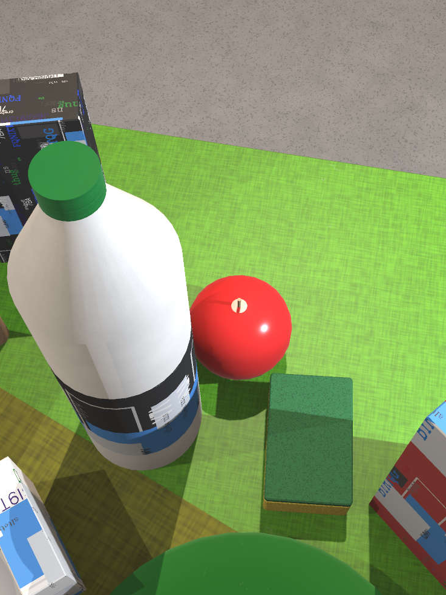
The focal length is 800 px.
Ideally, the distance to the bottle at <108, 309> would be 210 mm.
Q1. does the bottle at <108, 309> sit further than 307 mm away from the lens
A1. yes

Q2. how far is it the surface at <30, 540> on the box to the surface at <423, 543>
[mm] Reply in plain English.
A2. It's about 254 mm.

